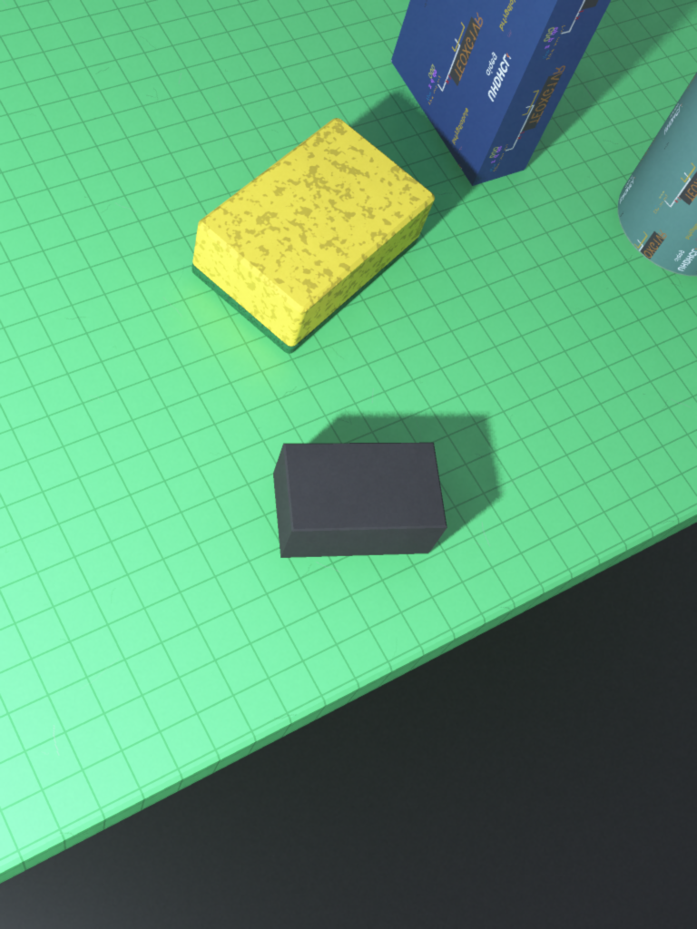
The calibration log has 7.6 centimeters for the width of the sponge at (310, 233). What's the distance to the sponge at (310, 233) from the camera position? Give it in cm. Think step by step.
True size ≈ 7.6 cm (as stated)
Endpoints: (260, 174), (362, 289)
Size in the image = √((362 - 260)² + (289 - 174)²) = 154 px
Focal length ≈ 1160 px
Depth = focal length · true size / size in the image = 1160 · 7.6 / 154 = 57.2 cm
